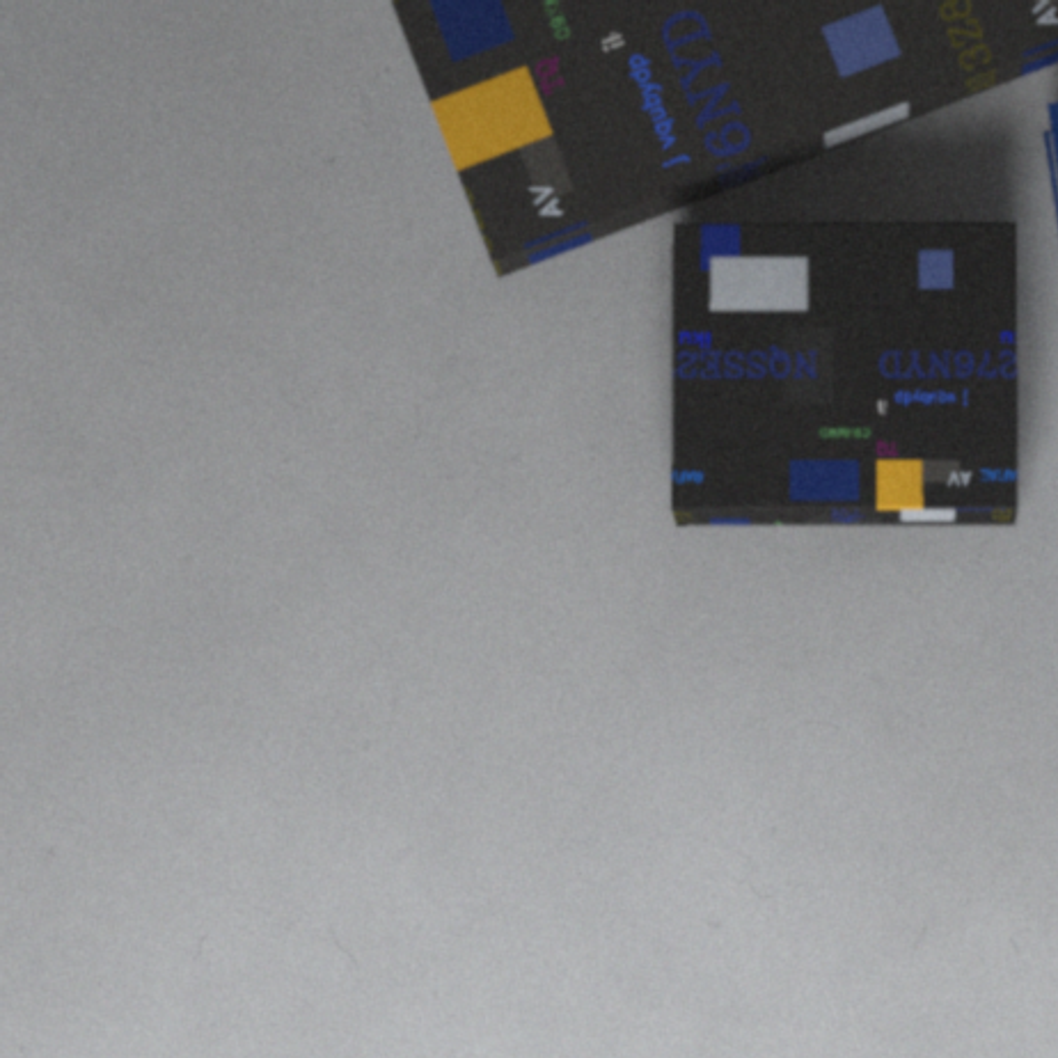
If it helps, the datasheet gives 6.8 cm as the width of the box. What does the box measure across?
6.8 cm
